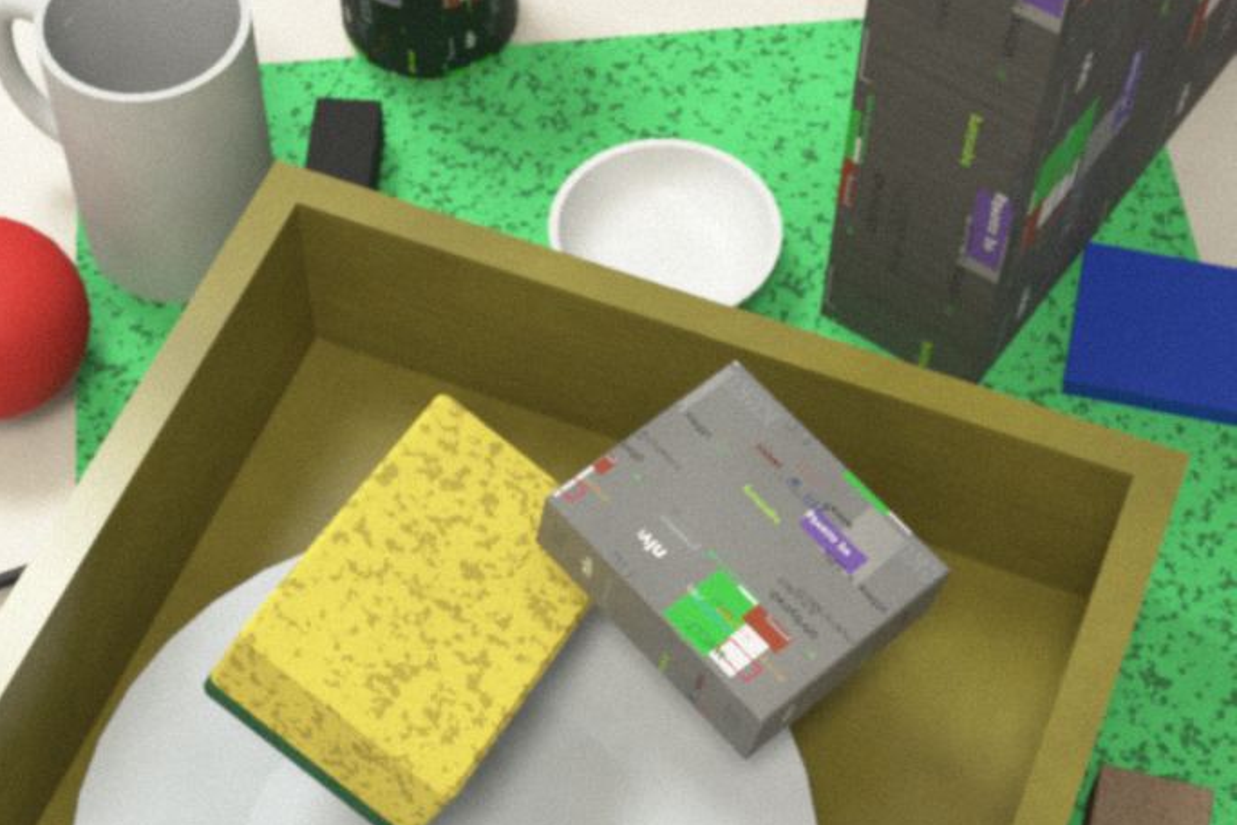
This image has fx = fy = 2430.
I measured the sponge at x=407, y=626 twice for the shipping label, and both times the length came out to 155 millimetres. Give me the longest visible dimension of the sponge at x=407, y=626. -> 155 millimetres.
